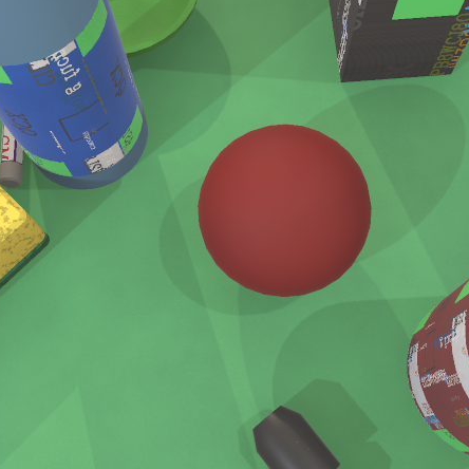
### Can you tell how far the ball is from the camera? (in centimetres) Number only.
22

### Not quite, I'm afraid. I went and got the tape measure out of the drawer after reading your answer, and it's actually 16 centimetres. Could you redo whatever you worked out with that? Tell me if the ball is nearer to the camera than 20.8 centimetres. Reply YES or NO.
YES

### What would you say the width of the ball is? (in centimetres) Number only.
4.5

